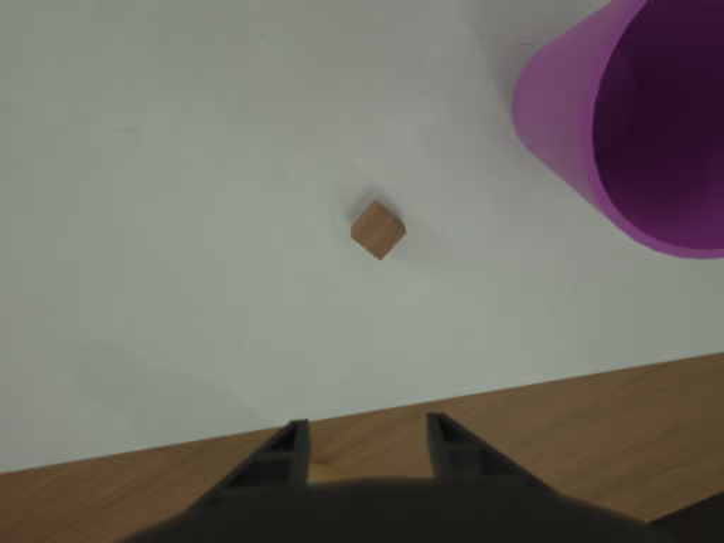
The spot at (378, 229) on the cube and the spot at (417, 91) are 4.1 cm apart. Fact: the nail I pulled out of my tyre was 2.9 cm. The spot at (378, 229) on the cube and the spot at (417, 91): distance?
4.1 cm.

